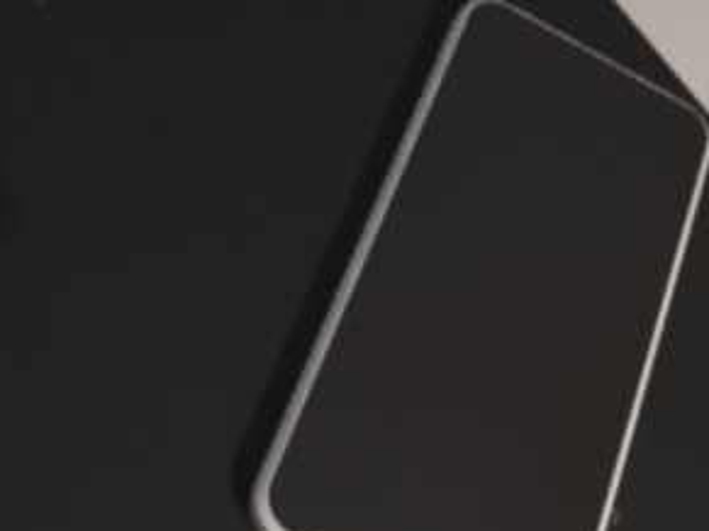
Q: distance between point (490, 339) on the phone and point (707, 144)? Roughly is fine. 9cm
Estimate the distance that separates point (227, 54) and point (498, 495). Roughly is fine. 12cm
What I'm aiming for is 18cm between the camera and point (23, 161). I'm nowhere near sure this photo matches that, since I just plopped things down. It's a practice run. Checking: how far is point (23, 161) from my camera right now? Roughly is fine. 28cm
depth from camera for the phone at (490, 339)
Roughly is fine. 29cm
